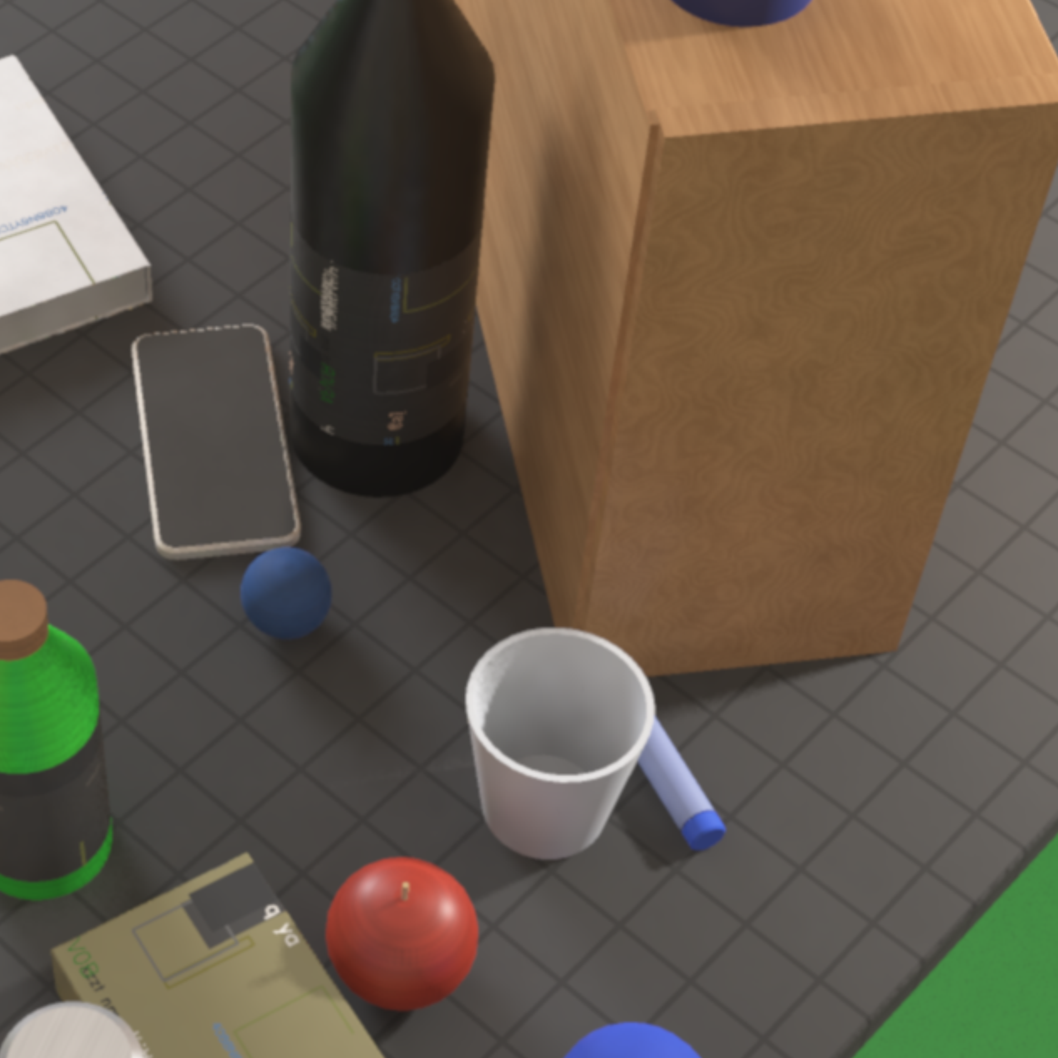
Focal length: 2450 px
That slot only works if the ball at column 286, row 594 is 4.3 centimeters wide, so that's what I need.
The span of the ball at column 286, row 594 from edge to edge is 4.2 centimeters.
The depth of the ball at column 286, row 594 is 112.2 centimeters.
